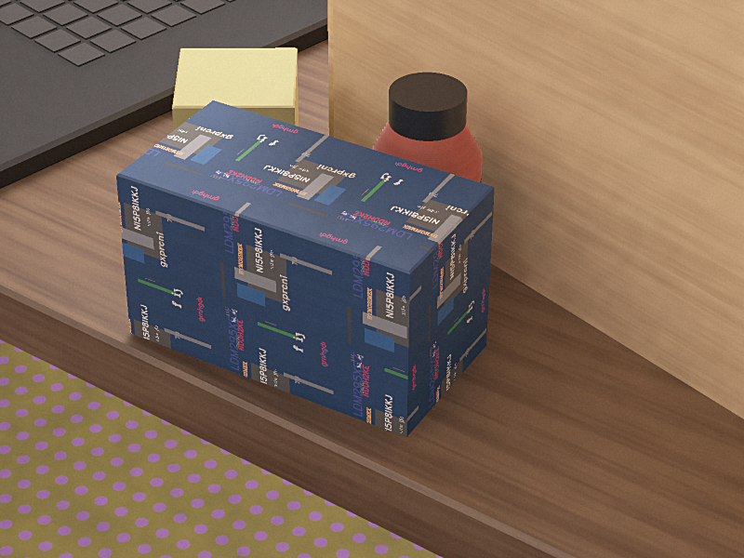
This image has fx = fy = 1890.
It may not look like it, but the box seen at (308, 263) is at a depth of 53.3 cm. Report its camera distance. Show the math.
Depth = 53.3 cm (given)
There's nothing to calculate: the depth is 53.3 cm.
